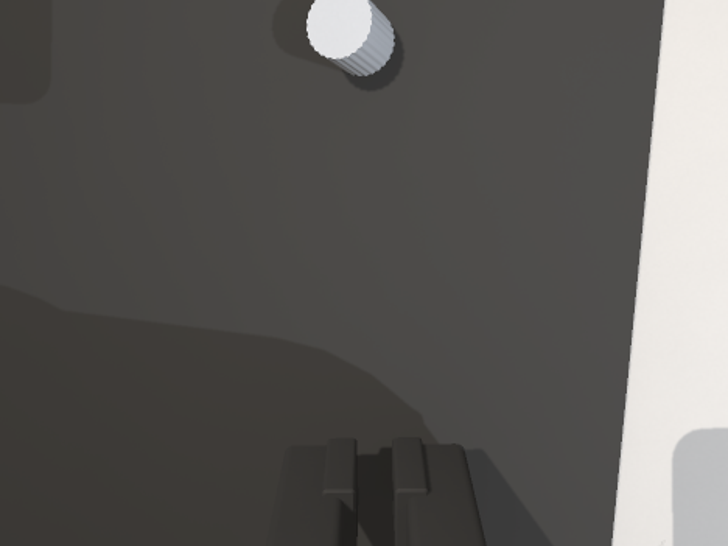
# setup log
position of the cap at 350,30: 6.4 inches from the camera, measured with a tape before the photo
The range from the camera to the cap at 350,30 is 6.4 inches.
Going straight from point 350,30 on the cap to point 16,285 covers 6.3 inches.
